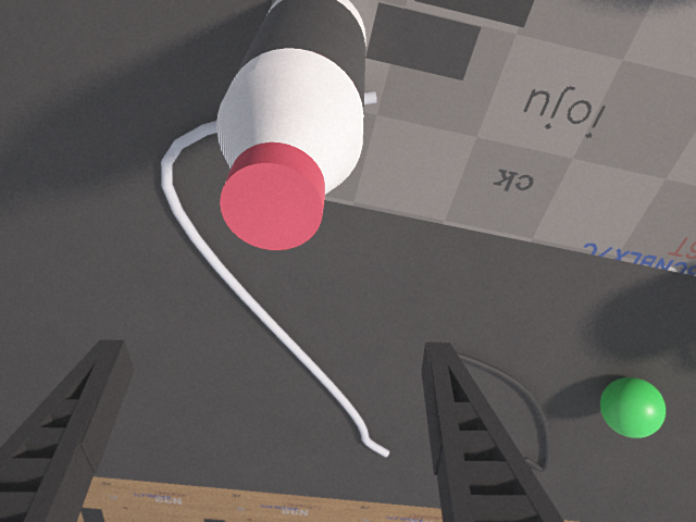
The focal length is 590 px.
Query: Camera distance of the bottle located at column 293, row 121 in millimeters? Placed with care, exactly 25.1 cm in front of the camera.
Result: 251
